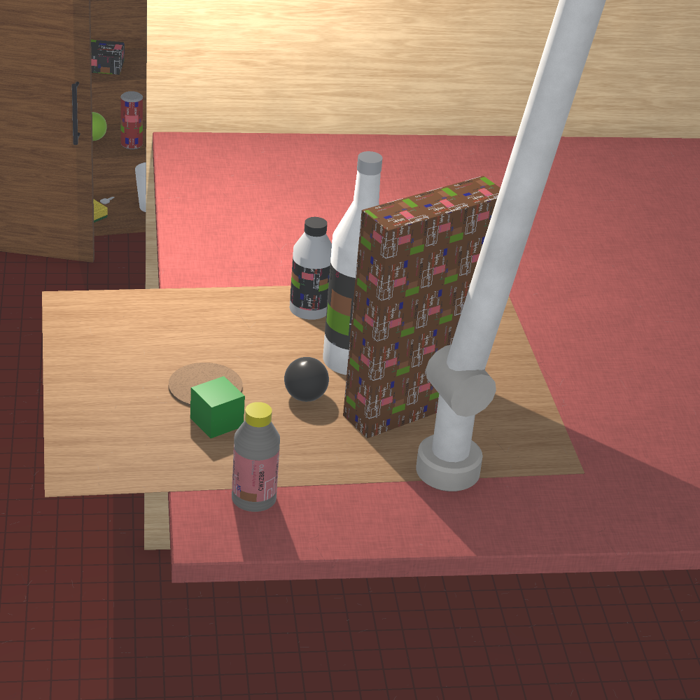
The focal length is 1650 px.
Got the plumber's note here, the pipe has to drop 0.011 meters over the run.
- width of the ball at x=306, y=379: 0.06 meters
